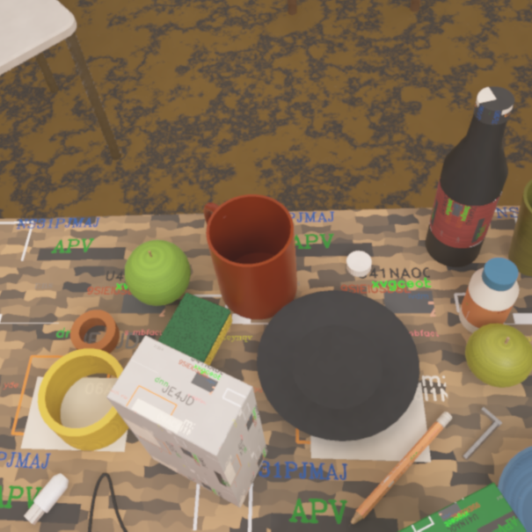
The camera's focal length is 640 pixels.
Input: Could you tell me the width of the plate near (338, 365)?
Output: Something like 163 millimetres.
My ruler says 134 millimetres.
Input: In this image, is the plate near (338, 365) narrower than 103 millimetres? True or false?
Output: False
